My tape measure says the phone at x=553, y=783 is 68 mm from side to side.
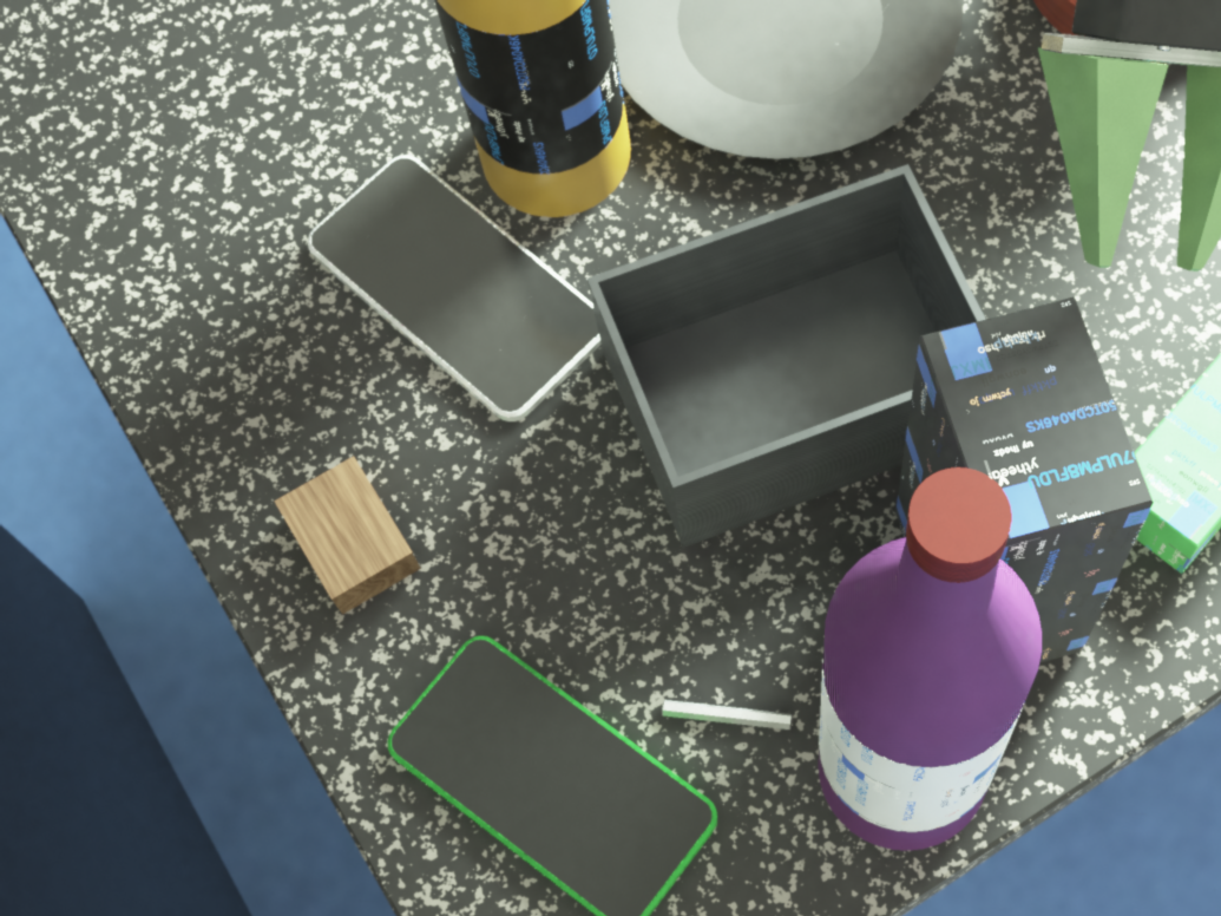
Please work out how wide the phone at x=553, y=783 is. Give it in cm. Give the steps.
Physical size ~ 6.8 cm (from the question)
There's nothing to calculate: the width is 6.8 cm.
